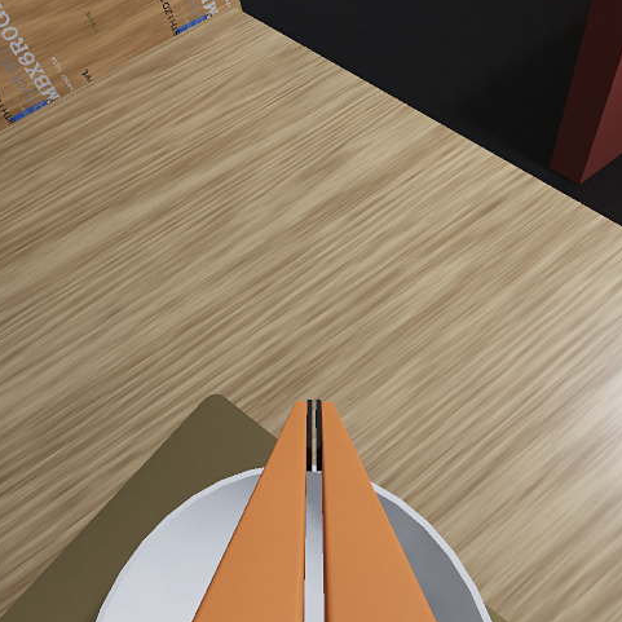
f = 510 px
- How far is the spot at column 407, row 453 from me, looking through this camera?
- The depth of the spot at column 407, row 453 is 29.1 cm.
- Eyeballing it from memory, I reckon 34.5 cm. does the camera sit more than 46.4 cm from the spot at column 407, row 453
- No.
